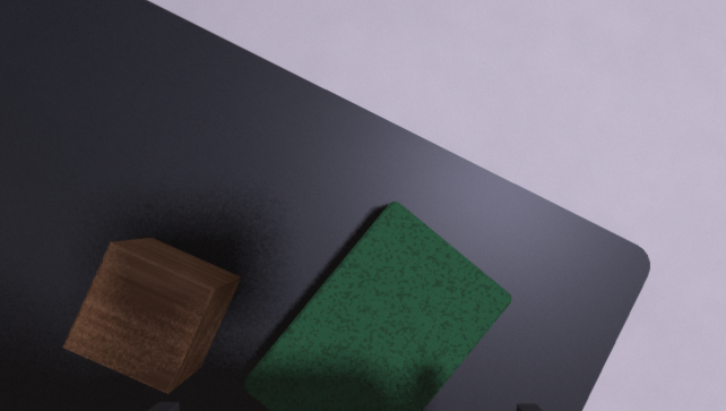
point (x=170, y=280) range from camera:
22.9 cm
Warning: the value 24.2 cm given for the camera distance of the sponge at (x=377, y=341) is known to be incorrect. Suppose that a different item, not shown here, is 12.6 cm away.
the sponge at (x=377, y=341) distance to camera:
23.3 cm
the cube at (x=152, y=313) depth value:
23 cm
